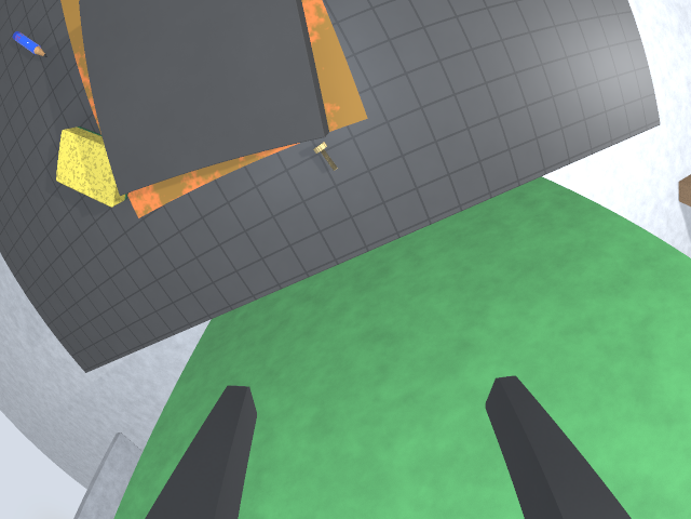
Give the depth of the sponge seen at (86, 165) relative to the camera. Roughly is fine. approx. 0.31 m
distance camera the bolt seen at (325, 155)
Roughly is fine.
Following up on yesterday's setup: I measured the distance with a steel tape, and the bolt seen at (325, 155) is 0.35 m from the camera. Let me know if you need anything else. 0.35 m
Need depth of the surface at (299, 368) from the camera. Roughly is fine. approx. 0.64 m
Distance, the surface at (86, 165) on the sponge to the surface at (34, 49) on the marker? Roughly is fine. approx. 0.23 m
